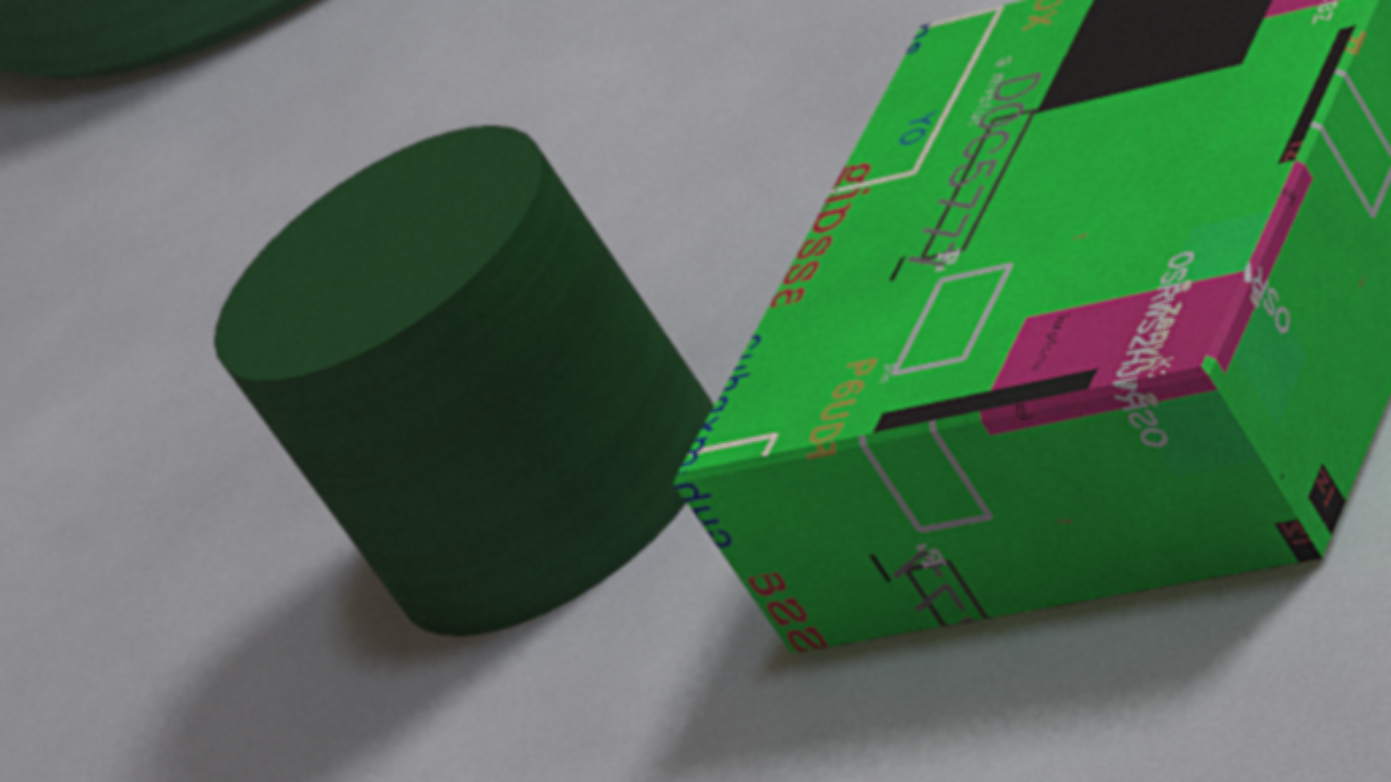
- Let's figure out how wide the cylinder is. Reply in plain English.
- I'd say 0.046 m.
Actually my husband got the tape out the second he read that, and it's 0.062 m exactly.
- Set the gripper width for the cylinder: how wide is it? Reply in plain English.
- 0.062 m
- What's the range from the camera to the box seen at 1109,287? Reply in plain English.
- The depth is 0.838 m.
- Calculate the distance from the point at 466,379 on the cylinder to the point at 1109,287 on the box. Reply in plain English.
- I get 0.123 m.
